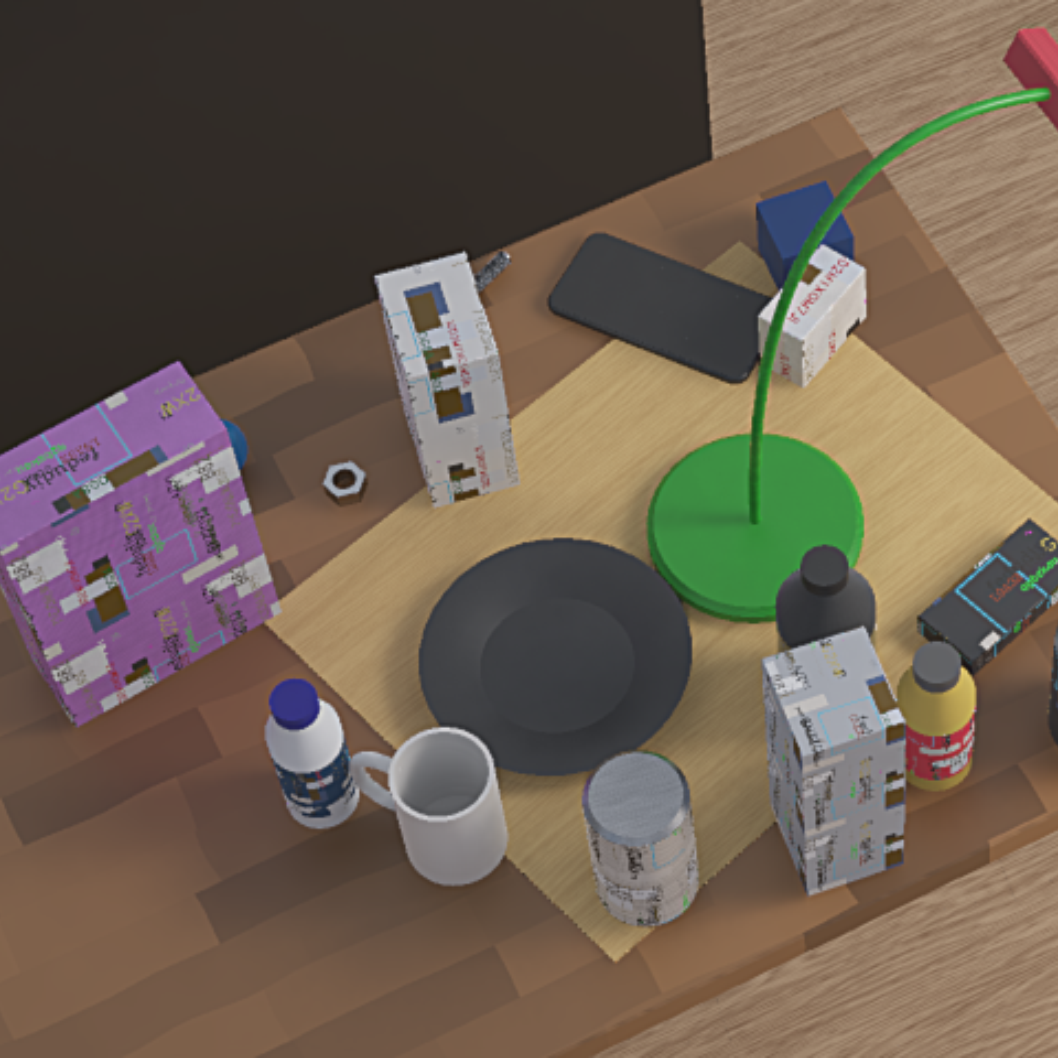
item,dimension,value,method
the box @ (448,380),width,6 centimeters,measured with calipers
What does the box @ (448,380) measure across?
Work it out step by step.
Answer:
Physical size = 6.0 cm, as given
Answer: 6.0 cm
